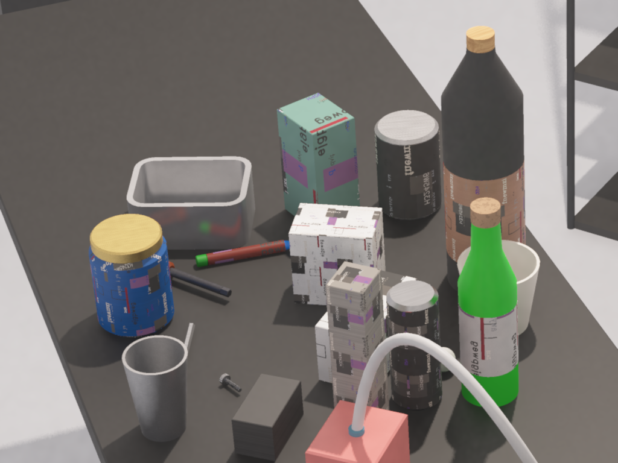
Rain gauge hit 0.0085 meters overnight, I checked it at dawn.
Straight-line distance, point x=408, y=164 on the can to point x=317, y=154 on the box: 0.11 meters.
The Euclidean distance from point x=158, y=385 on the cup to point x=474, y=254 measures 0.34 meters.
